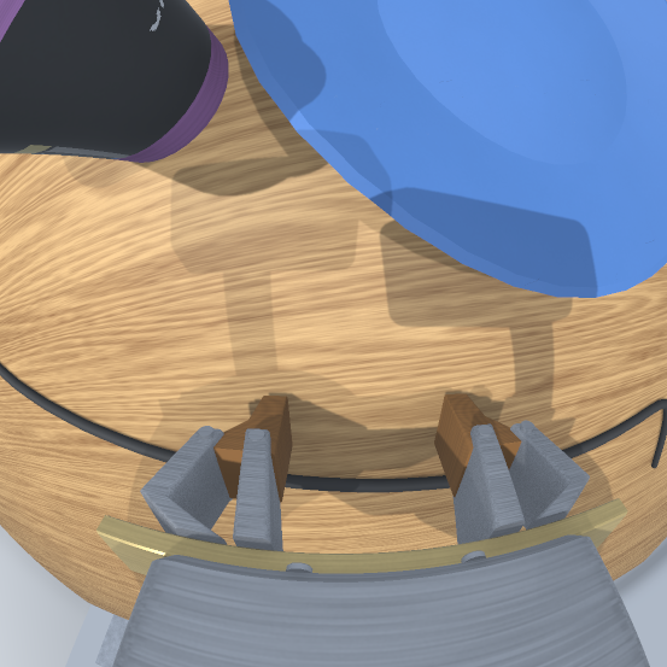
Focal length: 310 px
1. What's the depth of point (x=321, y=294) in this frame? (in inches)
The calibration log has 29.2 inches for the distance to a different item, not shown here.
Approx. 3.7 inches
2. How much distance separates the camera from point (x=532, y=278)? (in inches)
Approx. 2.6 inches
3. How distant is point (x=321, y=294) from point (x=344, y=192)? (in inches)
Approx. 1.2 inches
